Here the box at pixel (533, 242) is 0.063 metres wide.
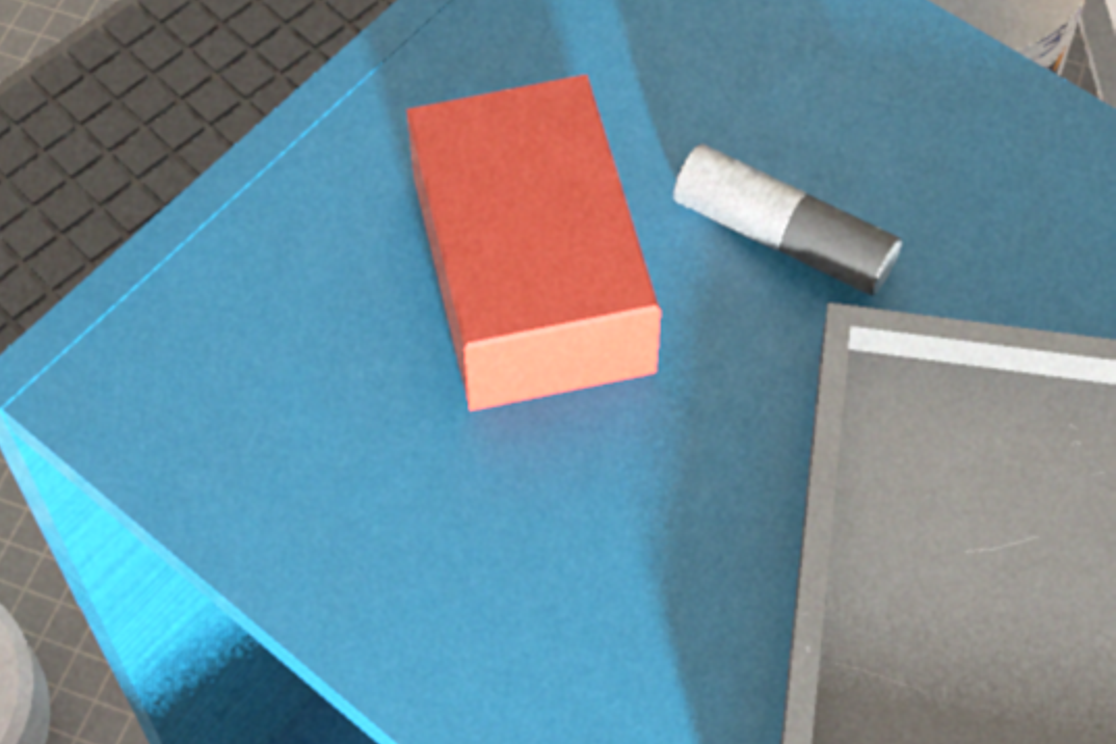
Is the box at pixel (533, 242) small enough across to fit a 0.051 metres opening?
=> no
